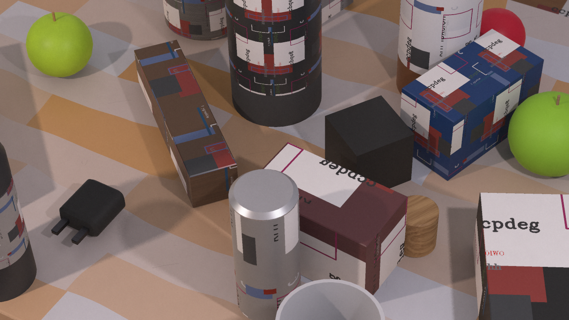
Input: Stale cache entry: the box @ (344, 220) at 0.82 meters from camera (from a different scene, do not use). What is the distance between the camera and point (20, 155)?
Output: 1.119 meters or so.
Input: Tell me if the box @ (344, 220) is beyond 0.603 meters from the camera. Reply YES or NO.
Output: YES
